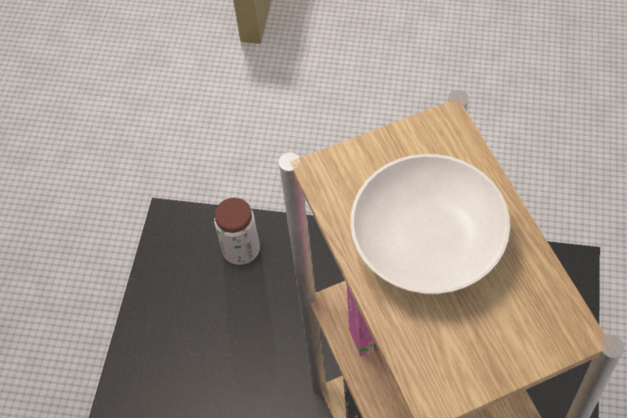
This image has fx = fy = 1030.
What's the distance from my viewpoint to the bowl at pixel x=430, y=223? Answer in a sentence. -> The camera is 995 mm from the bowl at pixel x=430, y=223.
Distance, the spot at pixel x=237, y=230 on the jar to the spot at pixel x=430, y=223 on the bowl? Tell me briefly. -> Just about 661 mm.
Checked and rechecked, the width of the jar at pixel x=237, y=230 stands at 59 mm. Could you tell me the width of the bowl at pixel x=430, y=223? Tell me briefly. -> 148 mm wide.
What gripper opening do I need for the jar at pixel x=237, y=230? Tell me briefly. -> 59 mm wide.
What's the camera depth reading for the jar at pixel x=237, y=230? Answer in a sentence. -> The camera is 1592 mm from the jar at pixel x=237, y=230.
